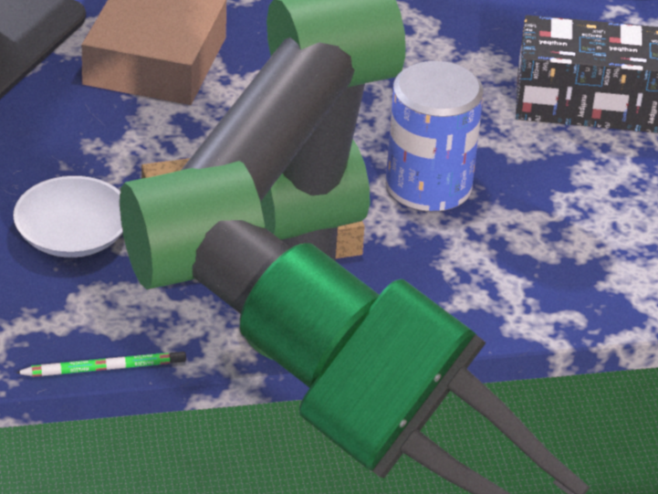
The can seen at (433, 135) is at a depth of 1.71 meters.
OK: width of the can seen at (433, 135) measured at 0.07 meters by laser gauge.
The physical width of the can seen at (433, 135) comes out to 0.07 meters.
